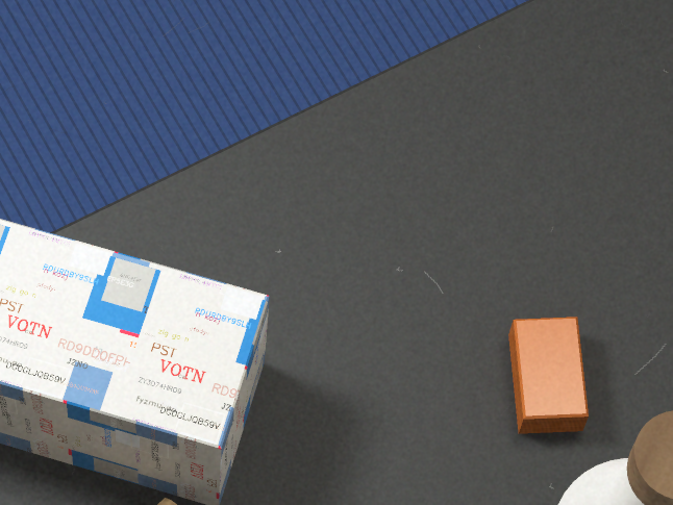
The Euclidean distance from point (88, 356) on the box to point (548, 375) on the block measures 19.2 cm.
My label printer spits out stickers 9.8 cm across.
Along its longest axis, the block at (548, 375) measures 4.5 cm.
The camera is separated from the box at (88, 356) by 107.2 cm.
